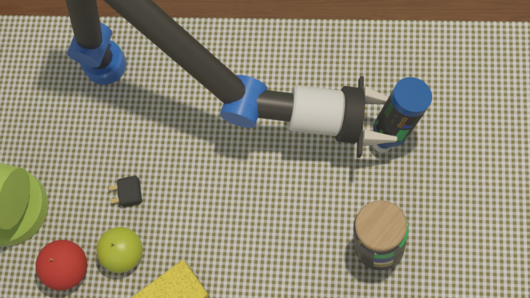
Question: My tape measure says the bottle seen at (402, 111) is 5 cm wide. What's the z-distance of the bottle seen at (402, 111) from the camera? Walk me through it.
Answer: Real size = 5.0 cm (given)
Endpoints: (384, 105), (415, 126)
Apparent size = sqrt((415 - 384)^2 + (126 - 105)^2) = 37 px
Focal length ≈ 830 px
Depth = focal length * real size / apparent size = 830 * 5.0 / 37 = 112.2 cm
